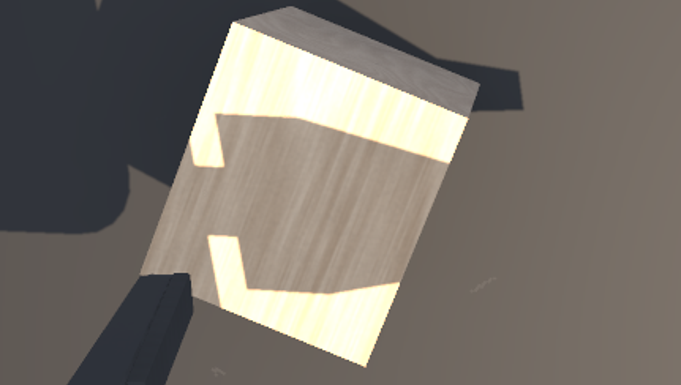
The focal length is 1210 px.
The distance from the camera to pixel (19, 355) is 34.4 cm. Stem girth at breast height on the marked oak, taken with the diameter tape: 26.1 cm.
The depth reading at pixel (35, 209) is 33.4 cm.
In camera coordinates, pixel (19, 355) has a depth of 34.4 cm.
